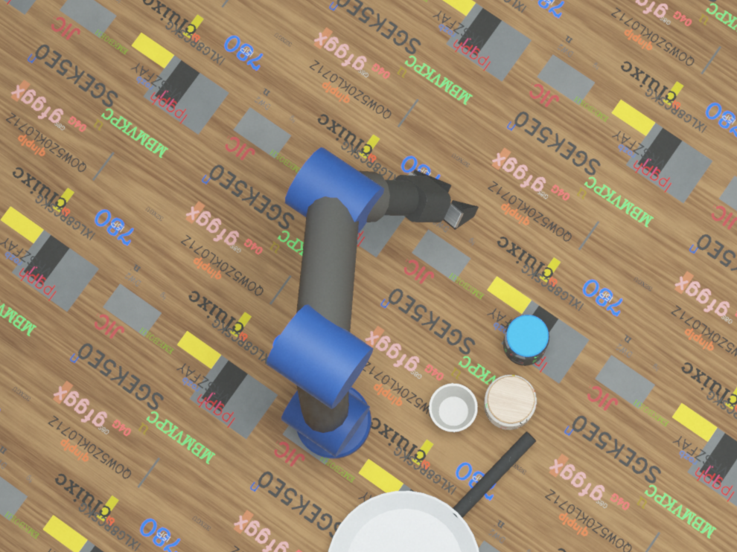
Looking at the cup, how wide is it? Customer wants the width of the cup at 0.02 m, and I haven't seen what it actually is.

approx. 0.07 m

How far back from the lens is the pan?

approx. 2.59 m

